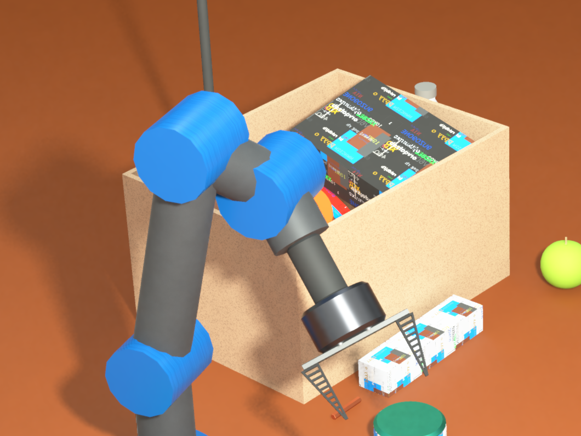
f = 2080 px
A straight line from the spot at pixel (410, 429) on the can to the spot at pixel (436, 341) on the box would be 0.2 m long.
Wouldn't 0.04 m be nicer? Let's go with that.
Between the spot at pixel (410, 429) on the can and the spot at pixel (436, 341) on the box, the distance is 0.2 m.
